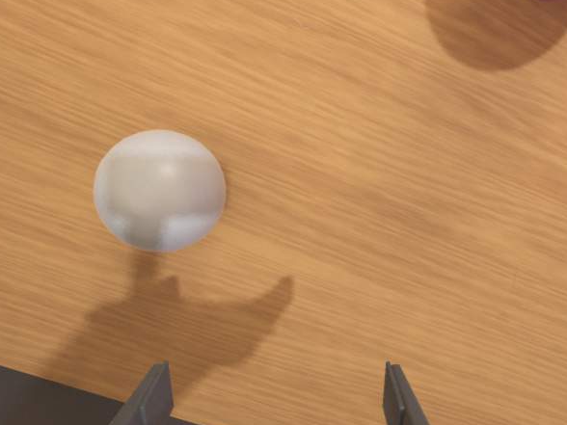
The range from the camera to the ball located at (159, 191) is 142 millimetres.
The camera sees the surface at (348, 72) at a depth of 173 millimetres.
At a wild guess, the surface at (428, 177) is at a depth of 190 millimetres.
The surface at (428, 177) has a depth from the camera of 188 millimetres.
